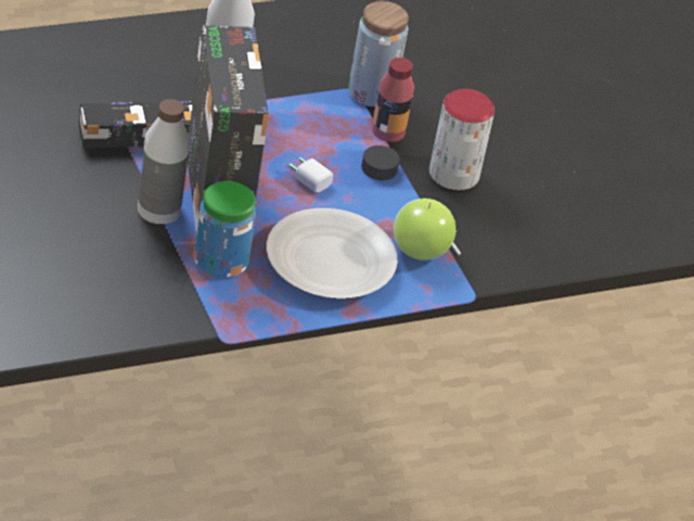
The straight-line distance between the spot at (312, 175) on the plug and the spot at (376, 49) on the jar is 0.2 metres.
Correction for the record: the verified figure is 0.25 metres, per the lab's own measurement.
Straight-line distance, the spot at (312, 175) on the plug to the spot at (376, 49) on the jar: 0.25 metres.
